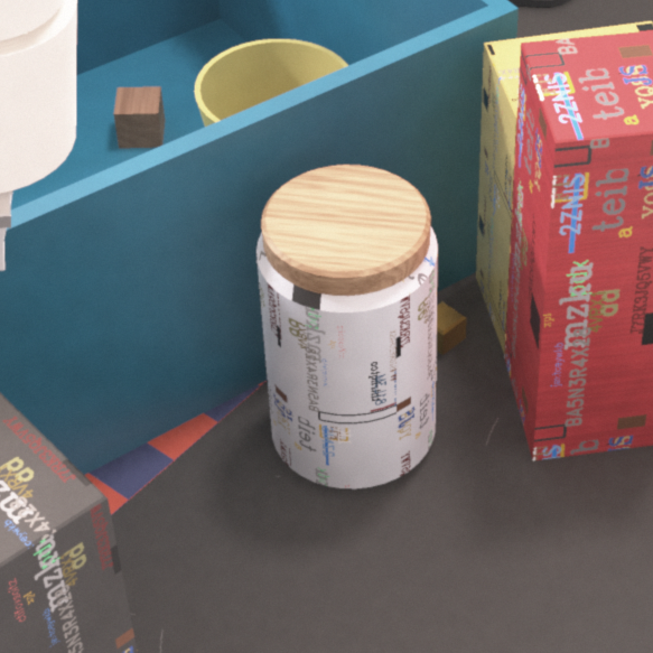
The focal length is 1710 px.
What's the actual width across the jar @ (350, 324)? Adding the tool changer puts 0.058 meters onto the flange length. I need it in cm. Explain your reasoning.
Distance from the camera ≈ 79.0 cm
Opposite edges: (263, 326), (436, 326)
Span in the image = 436 − 263 = 173 px
Actual span = distance from the camera × span in the image ÷ focal length = 79.0 × 173 ÷ 1710 = 8.0 cm
